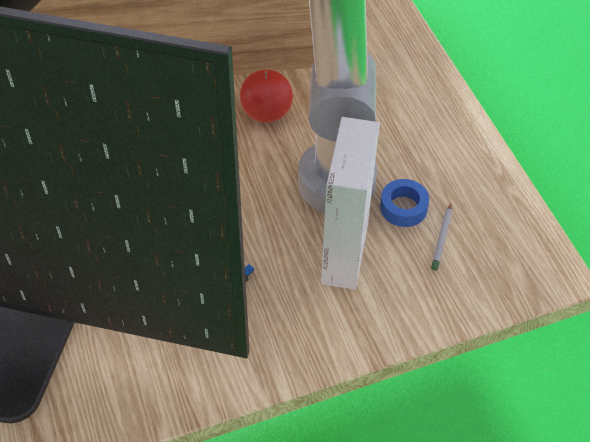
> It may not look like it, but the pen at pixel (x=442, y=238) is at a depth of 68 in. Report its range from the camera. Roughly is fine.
68 in.
